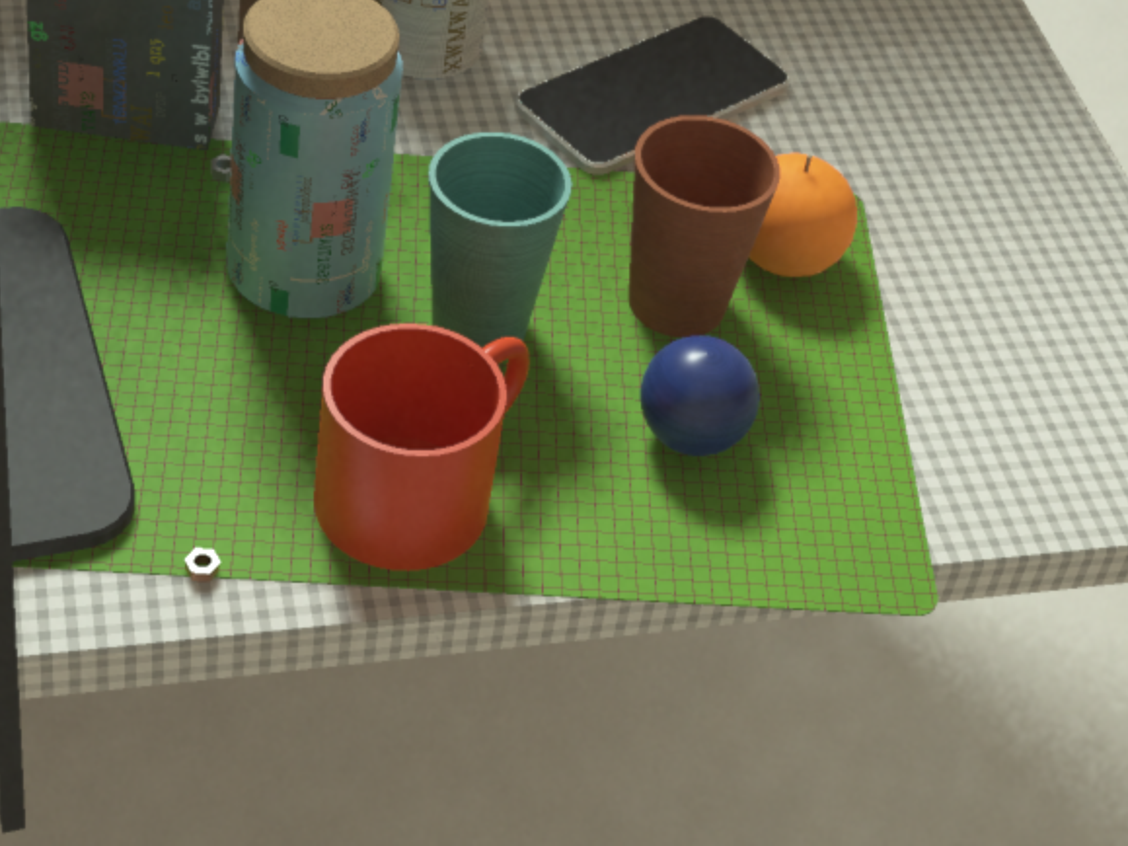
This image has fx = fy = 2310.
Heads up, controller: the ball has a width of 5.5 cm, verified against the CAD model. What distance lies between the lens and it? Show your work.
Actual span = 5.5 cm (given)
Edge pixels: (657, 353), (741, 437)
Apparent span = sqrt((741 - 657)^2 + (437 - 353)^2) = 119 px
Distance from the camera = focal length * actual span / apparent span = 2310 * 5.5 / 119 = 106.8 cm
